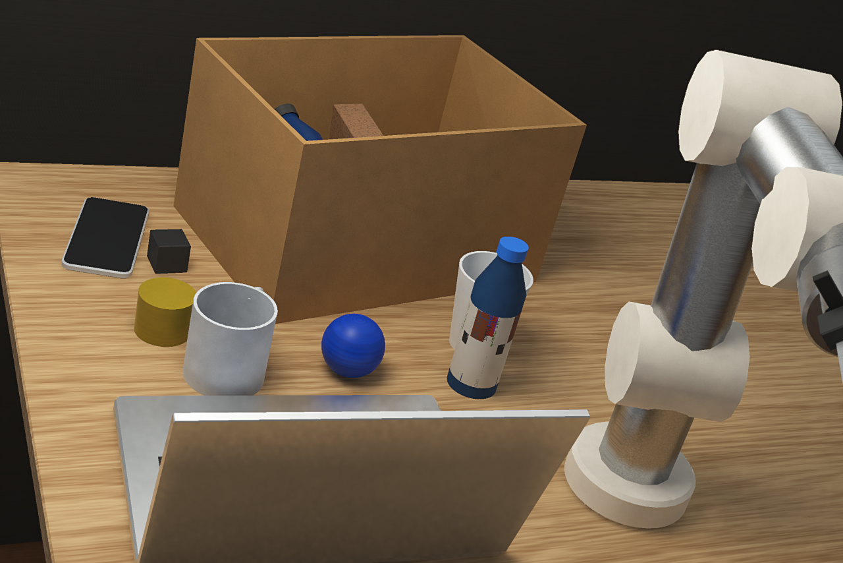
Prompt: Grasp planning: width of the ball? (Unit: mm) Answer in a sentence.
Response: For the ball, the width is 65 millimeters.

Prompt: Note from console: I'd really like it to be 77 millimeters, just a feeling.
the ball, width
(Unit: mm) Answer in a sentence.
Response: The width across the ball works out to 65 millimeters.

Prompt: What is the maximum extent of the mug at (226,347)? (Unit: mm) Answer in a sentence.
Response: The longest visible dimension of the mug at (226,347) is 115 millimeters.

